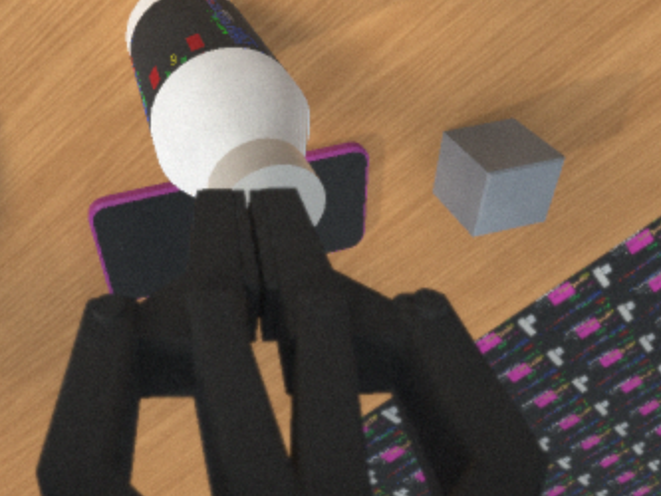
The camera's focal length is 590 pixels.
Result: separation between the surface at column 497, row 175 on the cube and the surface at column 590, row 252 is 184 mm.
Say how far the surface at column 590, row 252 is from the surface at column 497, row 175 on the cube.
184 mm
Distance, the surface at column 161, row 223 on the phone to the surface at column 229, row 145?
150 mm
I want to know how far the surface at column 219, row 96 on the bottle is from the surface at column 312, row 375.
107 mm
